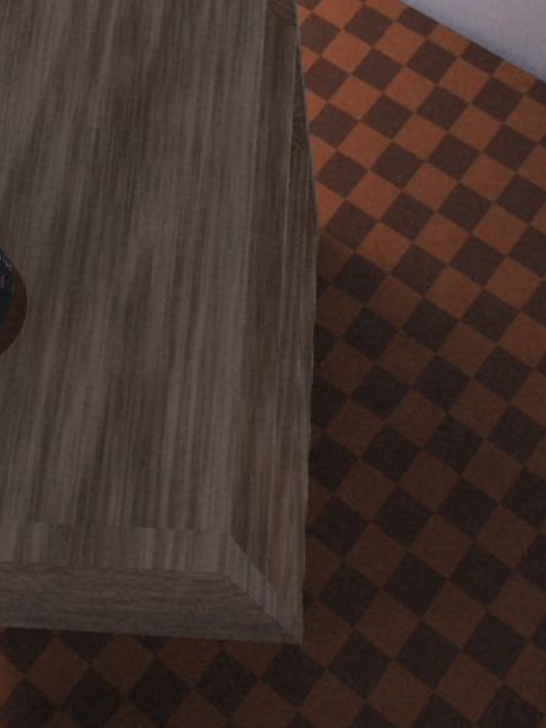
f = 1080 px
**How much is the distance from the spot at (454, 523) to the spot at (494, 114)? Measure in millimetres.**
approximately 306mm

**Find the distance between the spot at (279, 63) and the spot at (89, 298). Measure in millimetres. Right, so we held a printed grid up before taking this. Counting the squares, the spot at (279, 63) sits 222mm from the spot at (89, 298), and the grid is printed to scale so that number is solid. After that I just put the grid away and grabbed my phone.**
222mm

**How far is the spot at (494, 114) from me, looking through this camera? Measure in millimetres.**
approximately 807mm

